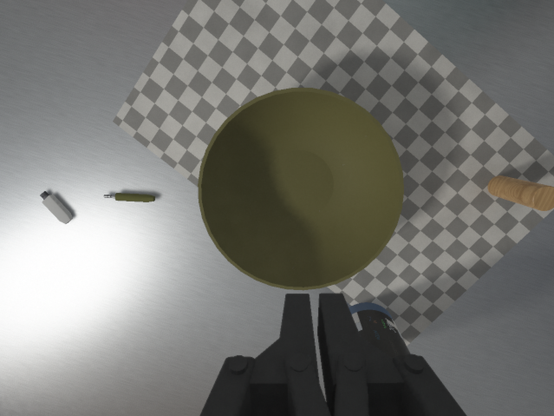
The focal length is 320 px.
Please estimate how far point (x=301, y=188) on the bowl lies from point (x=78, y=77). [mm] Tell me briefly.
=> It comes to 248 mm.
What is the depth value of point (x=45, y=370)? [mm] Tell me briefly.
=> Somewhere near 401 mm.
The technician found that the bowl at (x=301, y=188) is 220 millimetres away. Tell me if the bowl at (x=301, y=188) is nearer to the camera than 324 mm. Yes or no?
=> Yes.
